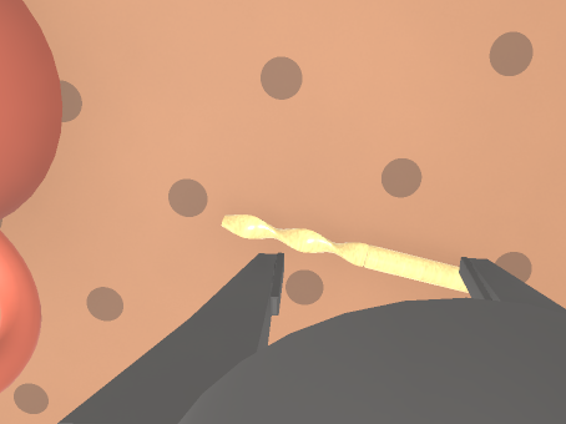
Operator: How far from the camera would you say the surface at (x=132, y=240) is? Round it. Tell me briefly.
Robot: Around 18 cm.
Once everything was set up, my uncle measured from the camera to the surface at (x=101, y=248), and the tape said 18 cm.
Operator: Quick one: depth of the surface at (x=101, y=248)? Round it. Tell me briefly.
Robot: The camera is 18 cm from the surface at (x=101, y=248).
